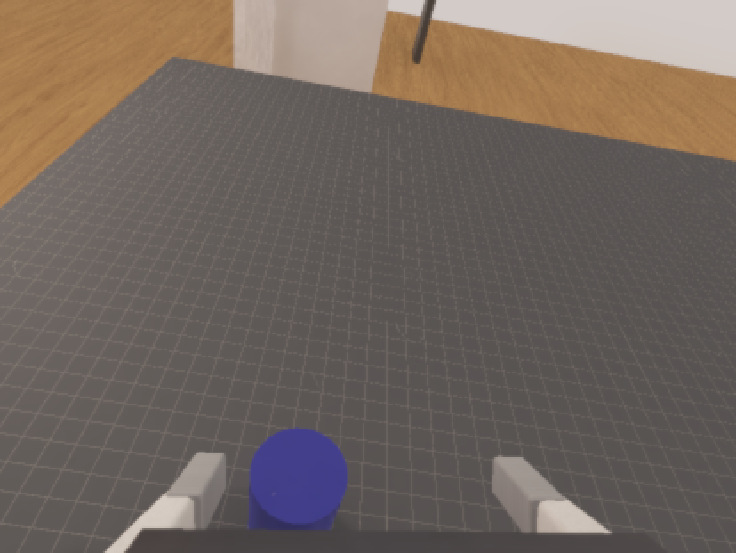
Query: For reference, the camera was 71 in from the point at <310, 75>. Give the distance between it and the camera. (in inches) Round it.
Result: It's 71 in.
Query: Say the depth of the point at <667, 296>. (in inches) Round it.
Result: Depth: 12 in.
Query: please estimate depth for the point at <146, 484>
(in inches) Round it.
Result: The depth is 6 in.
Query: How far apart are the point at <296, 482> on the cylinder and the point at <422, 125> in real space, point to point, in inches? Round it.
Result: 15 in
